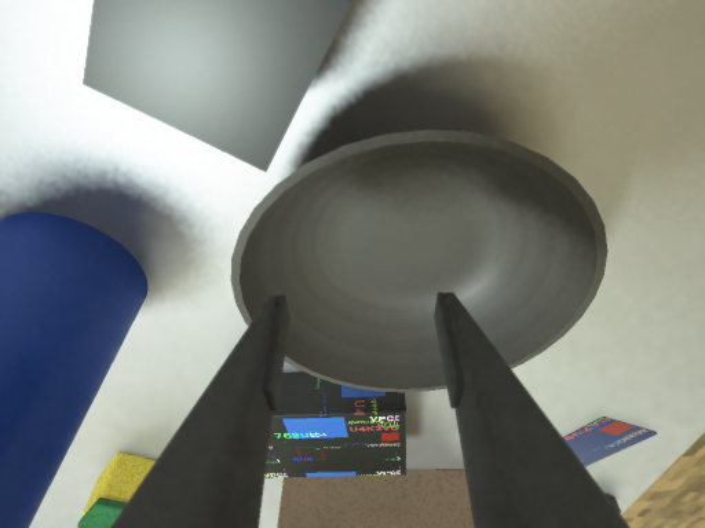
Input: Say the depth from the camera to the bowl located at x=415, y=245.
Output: 172mm
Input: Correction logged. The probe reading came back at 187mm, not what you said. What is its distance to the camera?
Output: 187mm
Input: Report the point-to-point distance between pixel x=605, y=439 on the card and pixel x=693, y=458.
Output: 2374mm
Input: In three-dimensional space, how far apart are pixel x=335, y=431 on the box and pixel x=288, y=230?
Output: 149mm
